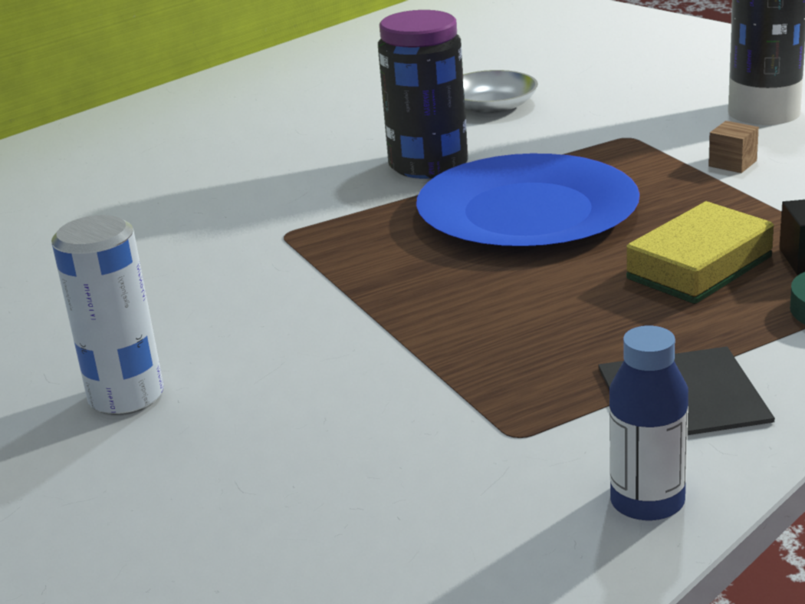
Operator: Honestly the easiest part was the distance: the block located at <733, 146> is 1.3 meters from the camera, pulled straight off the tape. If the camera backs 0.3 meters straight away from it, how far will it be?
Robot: 1.6 meters
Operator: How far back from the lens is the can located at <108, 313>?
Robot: about 0.923 meters
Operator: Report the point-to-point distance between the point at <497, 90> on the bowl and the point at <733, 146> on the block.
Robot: about 0.332 meters
